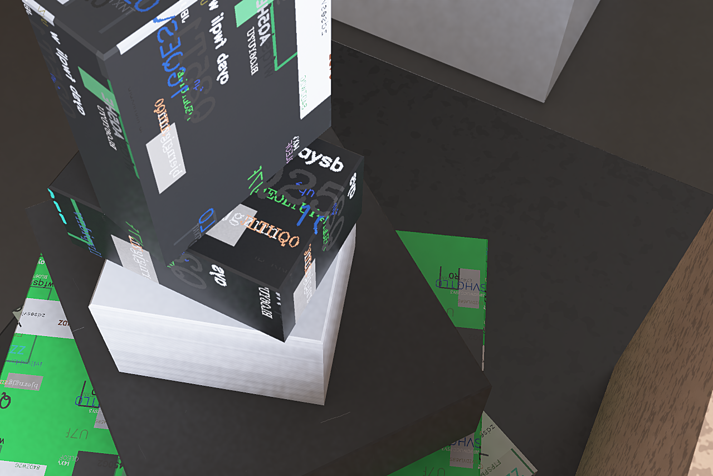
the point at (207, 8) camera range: 0.21 m
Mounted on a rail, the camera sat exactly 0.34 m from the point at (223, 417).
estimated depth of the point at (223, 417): 0.34 m
